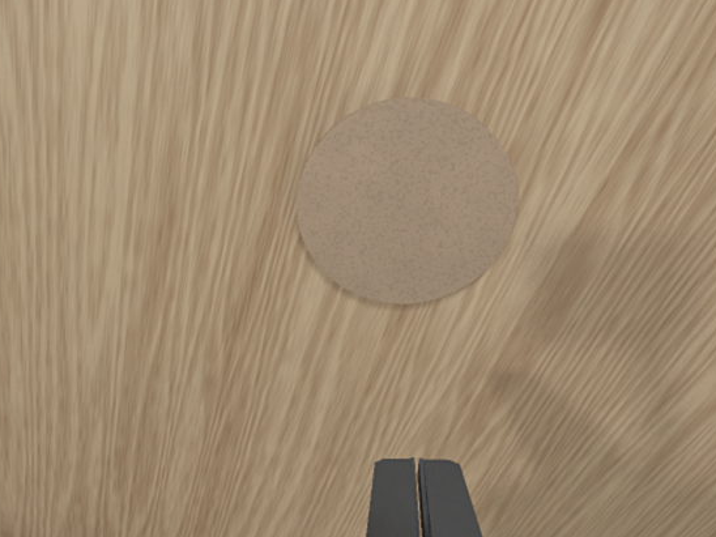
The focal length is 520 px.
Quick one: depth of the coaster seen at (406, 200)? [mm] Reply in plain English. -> About 201 millimetres from the camera.
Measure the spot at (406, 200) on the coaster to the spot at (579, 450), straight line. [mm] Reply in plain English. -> It comes to 178 millimetres.
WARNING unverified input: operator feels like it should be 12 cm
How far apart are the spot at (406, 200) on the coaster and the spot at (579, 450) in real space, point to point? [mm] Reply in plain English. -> They're about 178 millimetres apart.
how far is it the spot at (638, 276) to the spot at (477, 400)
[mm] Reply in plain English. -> It comes to 95 millimetres.
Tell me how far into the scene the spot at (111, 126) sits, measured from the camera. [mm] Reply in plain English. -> Its depth is about 193 millimetres.
